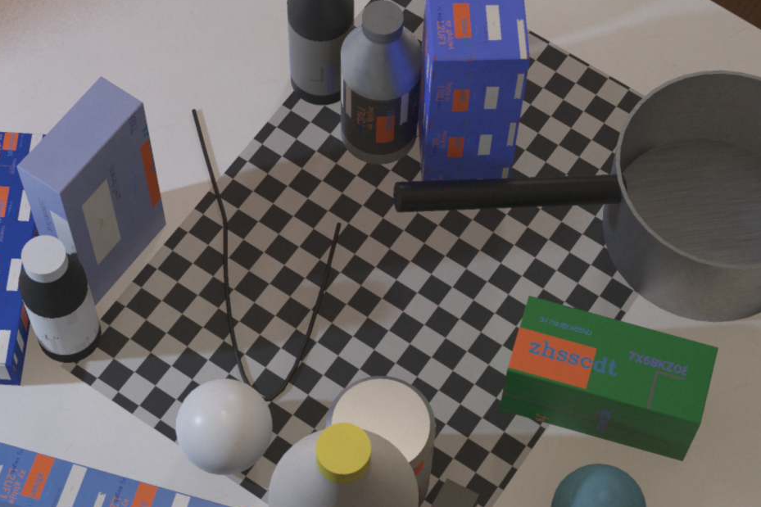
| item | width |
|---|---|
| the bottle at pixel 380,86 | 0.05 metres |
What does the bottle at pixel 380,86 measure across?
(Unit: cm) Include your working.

Physical size ≈ 5.0 cm, as given
No estimate is needed, so the answer is 5.0 cm.
